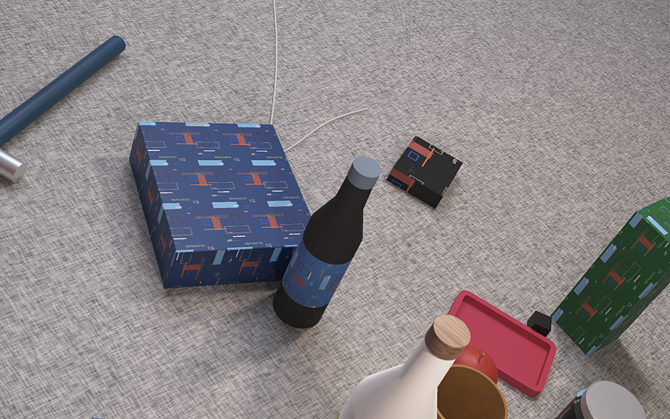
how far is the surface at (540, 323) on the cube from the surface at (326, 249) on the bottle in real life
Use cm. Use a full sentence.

The straight-line distance between the surface at (326, 249) on the bottle and the surface at (540, 323) on the cube is 34.6 centimeters.

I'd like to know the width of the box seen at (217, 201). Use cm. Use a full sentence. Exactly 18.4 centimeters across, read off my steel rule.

The box seen at (217, 201) has a width of 18.4 centimeters.

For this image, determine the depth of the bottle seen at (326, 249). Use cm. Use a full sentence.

The distance from the camera to the bottle seen at (326, 249) is 88.9 centimeters.

